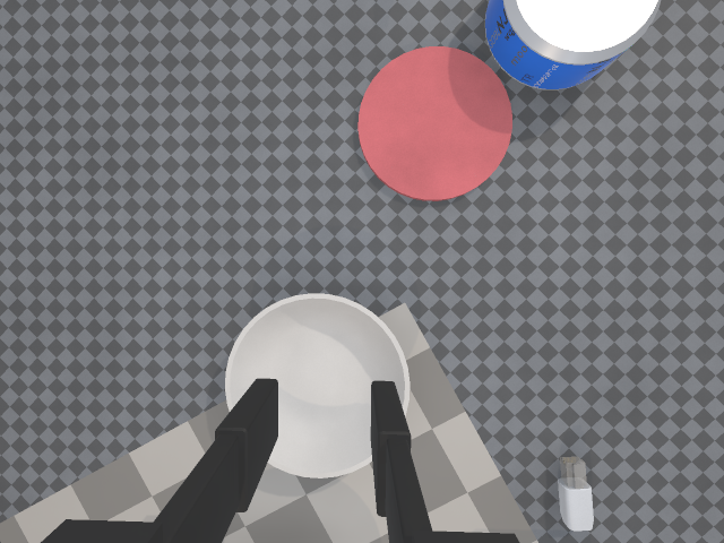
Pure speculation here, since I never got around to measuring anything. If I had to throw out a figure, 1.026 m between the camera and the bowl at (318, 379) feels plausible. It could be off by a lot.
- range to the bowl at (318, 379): 0.217 m
